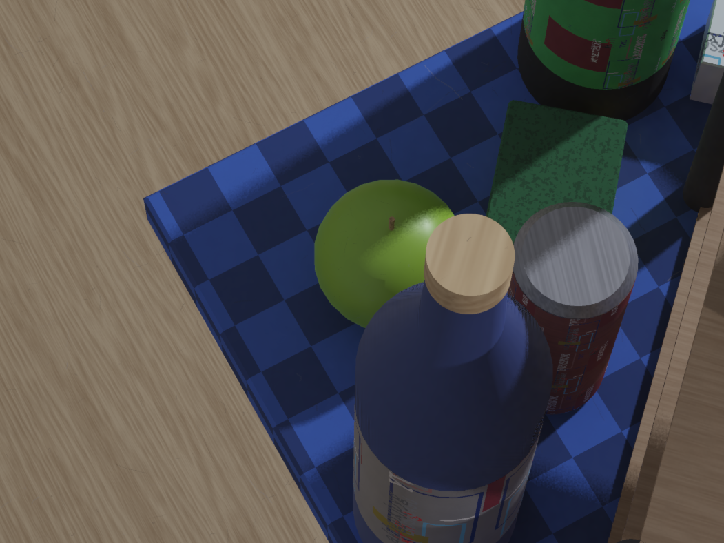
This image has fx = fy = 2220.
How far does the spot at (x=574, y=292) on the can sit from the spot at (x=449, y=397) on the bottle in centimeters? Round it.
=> 13
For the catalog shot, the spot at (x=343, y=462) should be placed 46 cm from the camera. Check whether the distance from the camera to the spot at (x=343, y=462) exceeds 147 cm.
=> no
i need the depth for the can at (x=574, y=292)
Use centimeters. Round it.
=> 92
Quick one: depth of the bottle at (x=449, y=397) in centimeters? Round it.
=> 81
